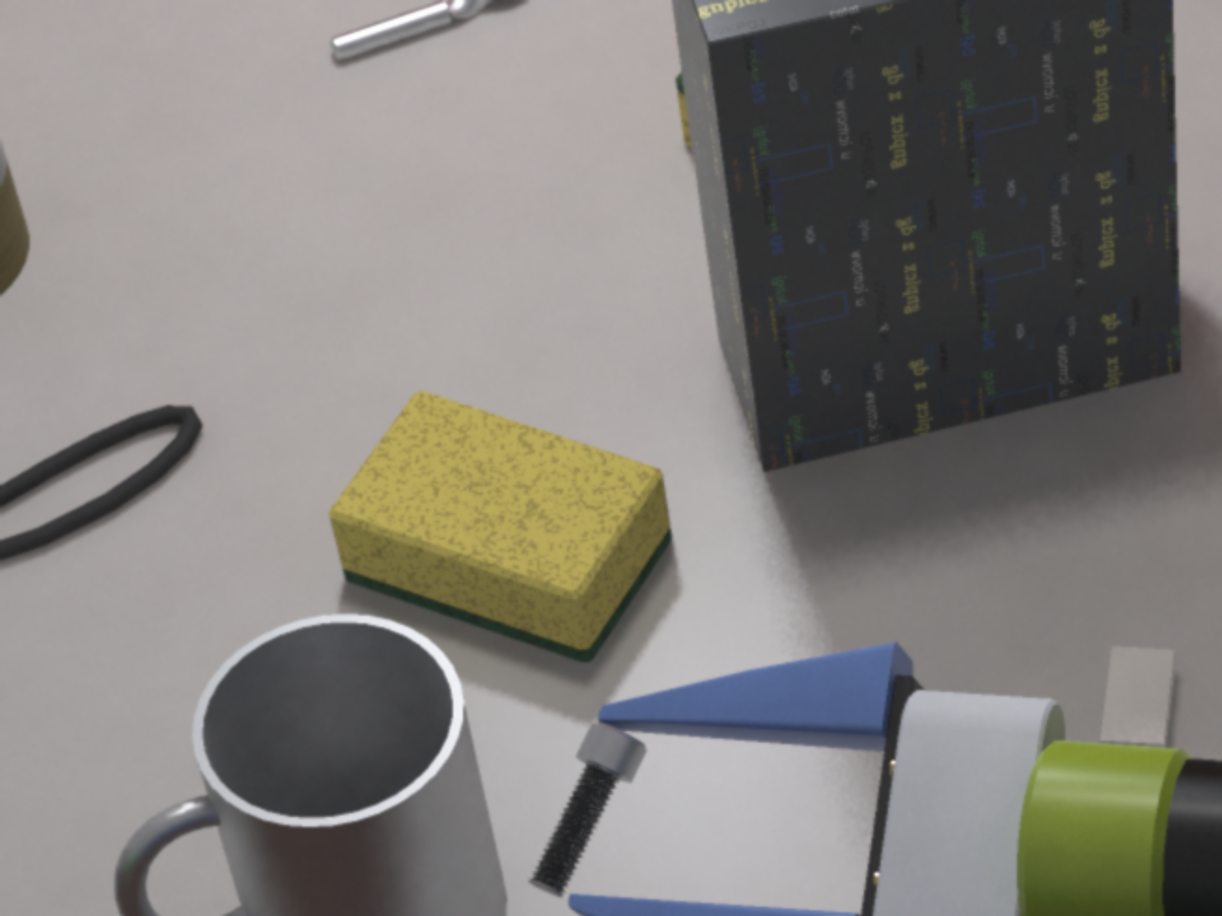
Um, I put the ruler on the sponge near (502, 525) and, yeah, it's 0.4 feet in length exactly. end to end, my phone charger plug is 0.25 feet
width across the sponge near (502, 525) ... 0.3 feet
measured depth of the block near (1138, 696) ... 5.7 feet
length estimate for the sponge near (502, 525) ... 0.4 feet
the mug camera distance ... 5.3 feet
